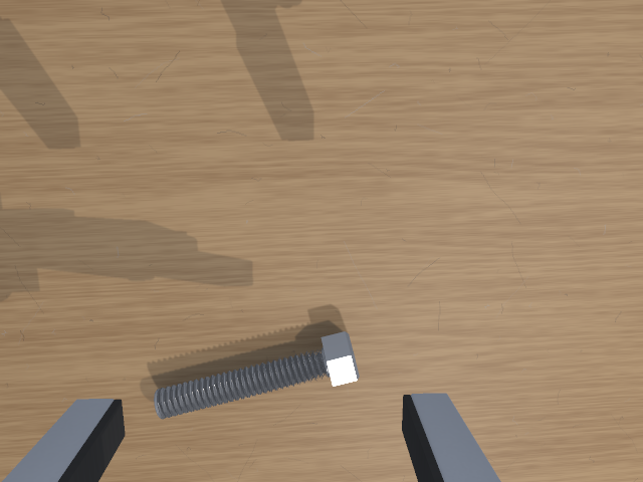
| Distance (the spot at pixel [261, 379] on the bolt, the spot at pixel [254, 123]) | 95 millimetres |
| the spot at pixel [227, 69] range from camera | 175 millimetres |
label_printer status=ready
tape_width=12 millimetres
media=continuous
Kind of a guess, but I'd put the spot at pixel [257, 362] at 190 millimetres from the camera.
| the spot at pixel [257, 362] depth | 203 millimetres |
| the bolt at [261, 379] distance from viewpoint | 191 millimetres |
